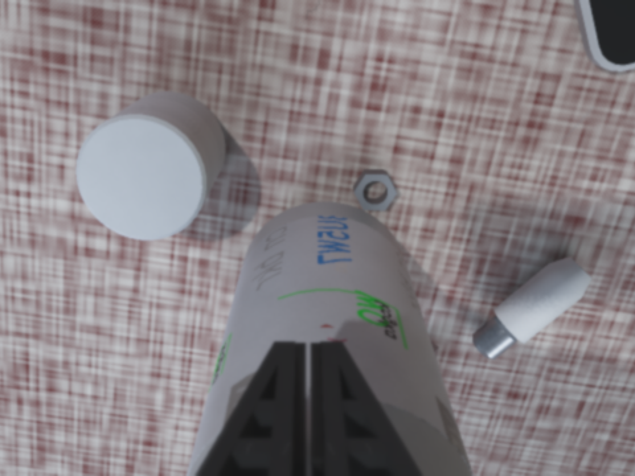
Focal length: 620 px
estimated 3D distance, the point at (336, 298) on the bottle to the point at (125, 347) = 125 millimetres
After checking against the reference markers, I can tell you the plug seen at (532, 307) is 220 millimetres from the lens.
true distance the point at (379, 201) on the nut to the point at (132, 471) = 161 millimetres
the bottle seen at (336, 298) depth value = 153 millimetres
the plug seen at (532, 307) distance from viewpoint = 220 millimetres
